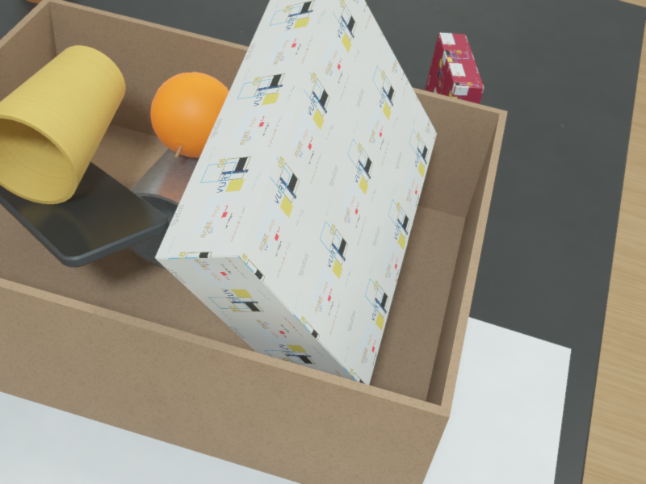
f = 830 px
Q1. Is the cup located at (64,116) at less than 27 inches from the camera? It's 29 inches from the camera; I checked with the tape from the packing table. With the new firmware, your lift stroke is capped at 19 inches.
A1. Nope

